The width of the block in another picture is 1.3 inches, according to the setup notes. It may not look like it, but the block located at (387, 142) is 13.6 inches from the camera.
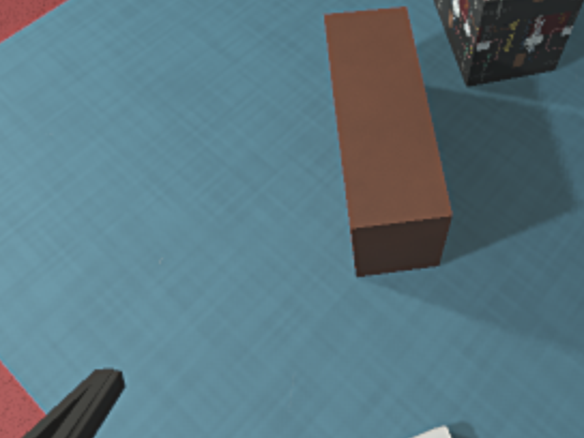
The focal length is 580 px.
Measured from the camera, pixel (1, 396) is 48.2 inches away.
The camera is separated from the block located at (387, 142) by 13.6 inches.
